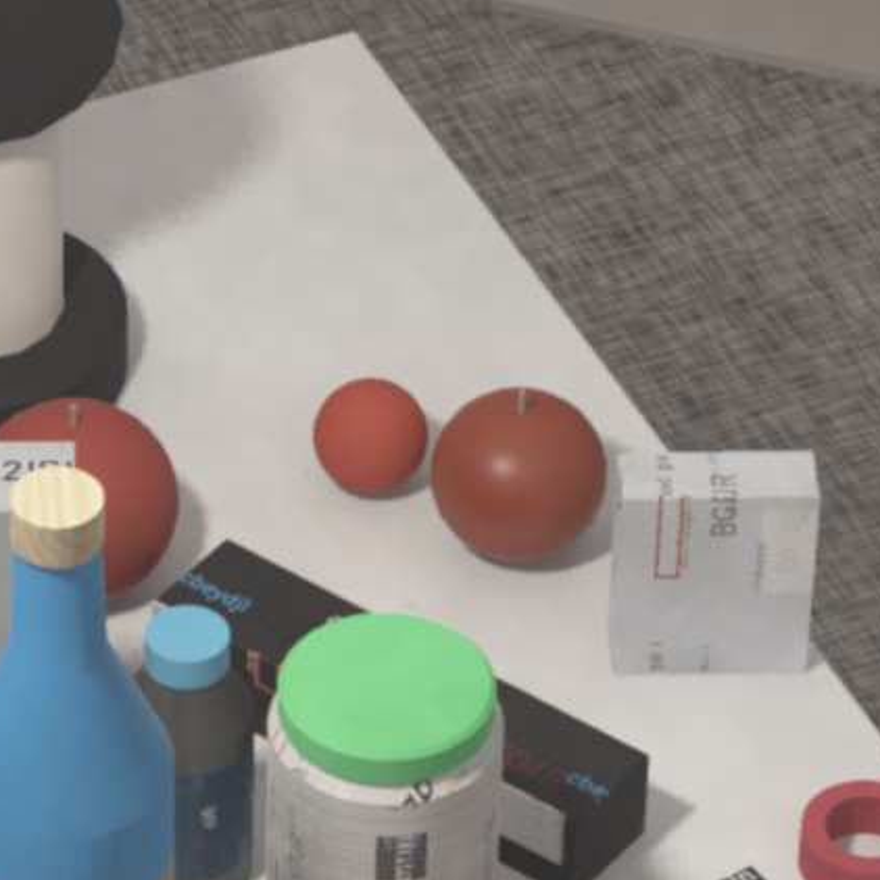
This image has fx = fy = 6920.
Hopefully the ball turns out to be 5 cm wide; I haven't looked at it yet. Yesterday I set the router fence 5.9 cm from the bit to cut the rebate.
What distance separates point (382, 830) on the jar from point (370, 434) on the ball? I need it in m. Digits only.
0.31
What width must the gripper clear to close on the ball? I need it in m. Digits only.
0.04
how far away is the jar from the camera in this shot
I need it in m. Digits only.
2.37
